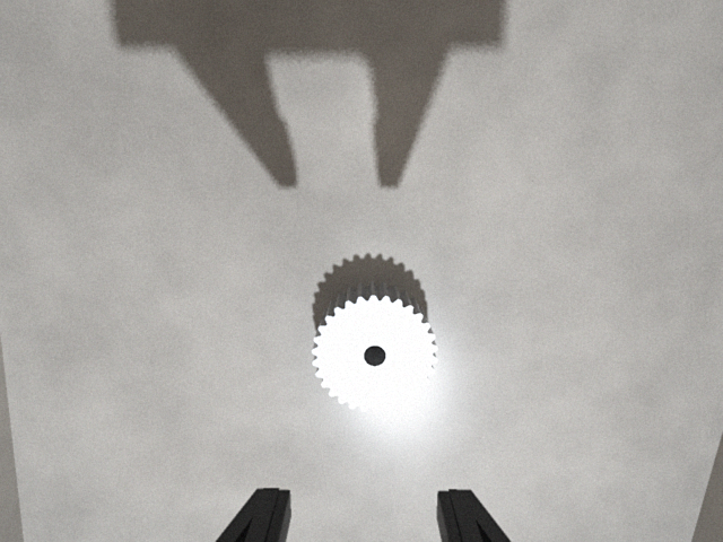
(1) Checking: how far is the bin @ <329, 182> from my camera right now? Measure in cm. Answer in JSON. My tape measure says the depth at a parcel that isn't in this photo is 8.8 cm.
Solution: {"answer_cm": 16.8}
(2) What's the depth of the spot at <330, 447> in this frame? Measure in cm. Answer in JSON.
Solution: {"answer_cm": 19.3}
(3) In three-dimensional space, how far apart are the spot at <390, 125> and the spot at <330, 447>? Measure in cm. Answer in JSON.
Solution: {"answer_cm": 13.5}
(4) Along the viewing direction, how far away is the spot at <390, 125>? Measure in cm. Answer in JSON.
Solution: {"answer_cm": 16.3}
